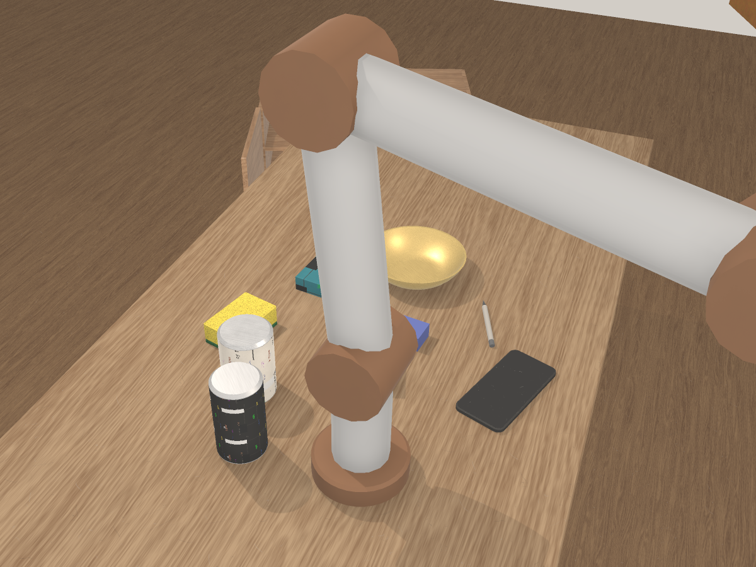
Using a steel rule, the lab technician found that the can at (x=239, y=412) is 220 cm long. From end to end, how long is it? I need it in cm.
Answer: 220 cm can't be right. It looks like about 13.1 cm.
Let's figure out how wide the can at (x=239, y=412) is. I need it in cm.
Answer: roughly 6.4 cm
